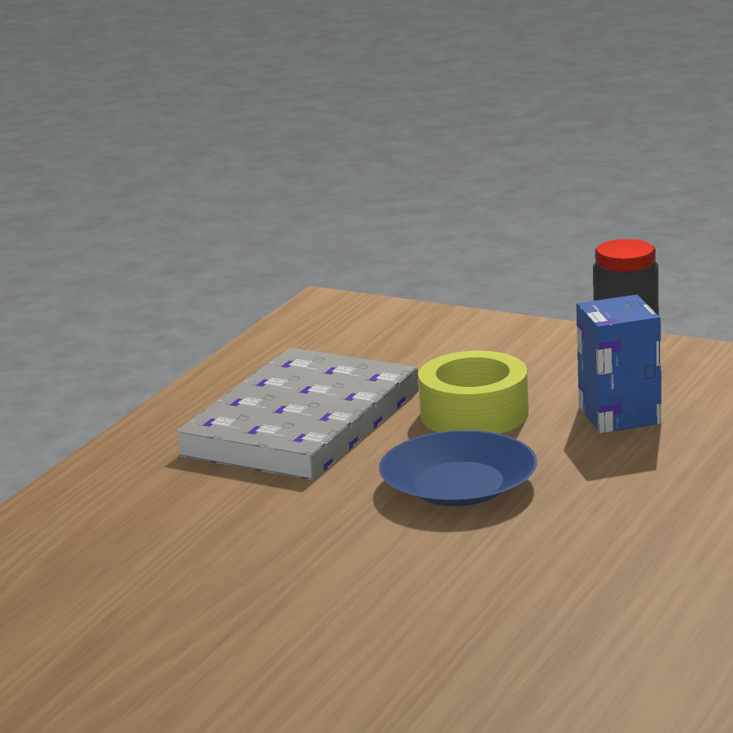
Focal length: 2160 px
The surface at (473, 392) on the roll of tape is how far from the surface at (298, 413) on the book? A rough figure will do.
About 0.2 metres
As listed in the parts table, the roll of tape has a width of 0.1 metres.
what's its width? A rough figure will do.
0.1 metres
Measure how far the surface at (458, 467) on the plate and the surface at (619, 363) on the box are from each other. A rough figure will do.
About 0.2 metres
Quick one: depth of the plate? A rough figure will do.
About 1.9 metres
